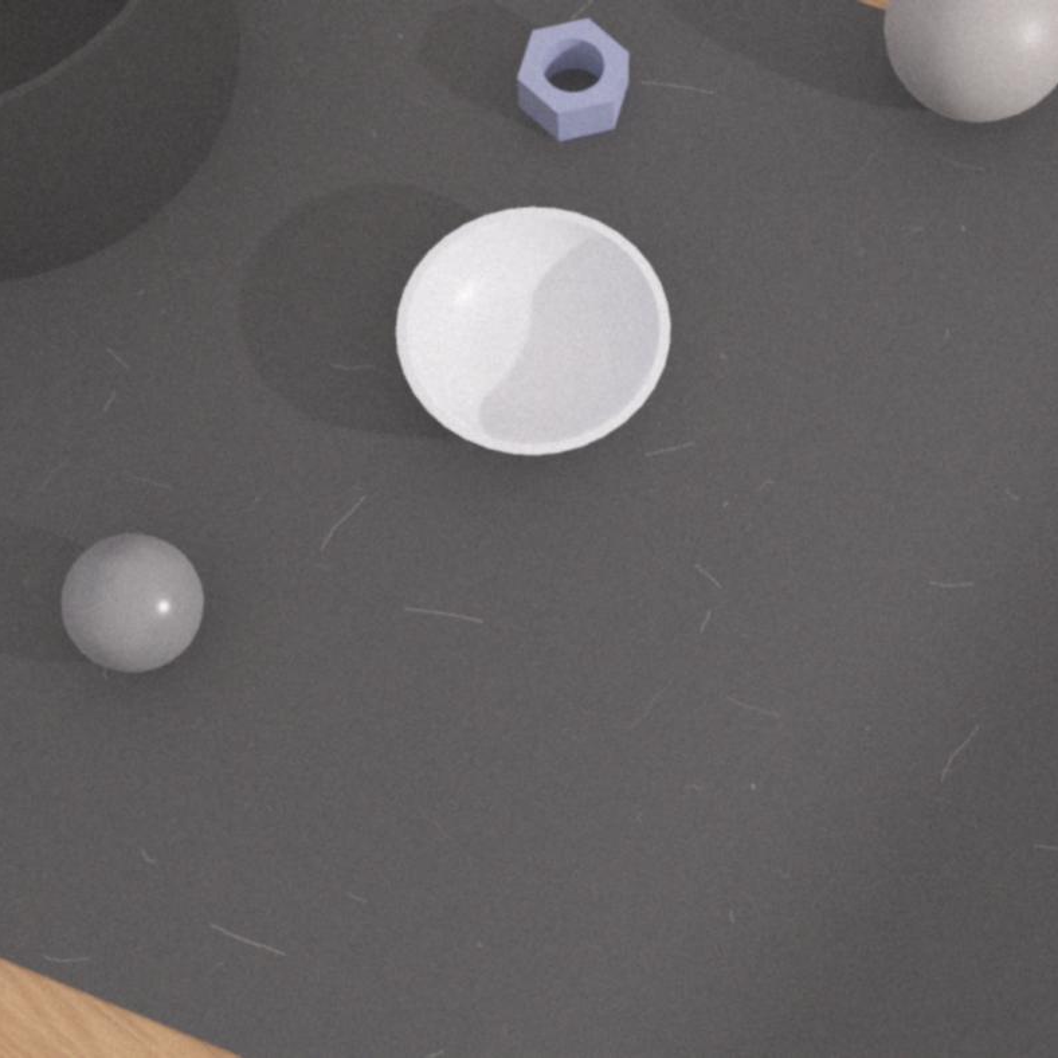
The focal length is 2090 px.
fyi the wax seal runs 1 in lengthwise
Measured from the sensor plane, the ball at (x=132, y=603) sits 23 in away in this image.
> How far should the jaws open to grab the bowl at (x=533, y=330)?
For the bowl at (x=533, y=330), the width is 3 in.
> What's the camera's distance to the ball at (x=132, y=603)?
Measured from the camera, the ball at (x=132, y=603) is 23 in away.
